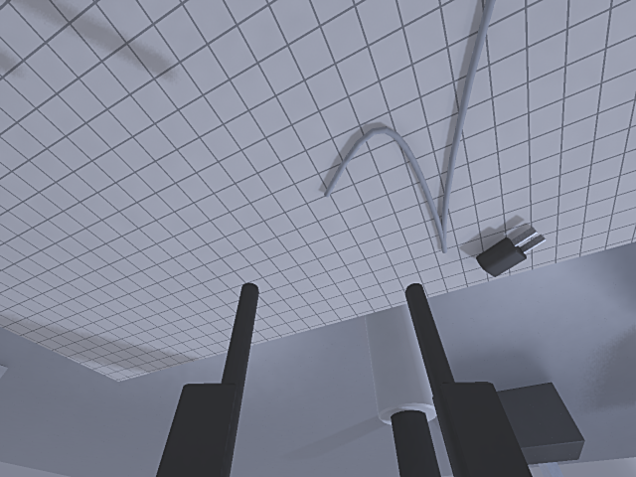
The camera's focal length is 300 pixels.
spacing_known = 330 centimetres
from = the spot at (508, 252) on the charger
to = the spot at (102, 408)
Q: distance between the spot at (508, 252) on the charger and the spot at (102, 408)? 330 centimetres
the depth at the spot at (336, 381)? 218.1 centimetres
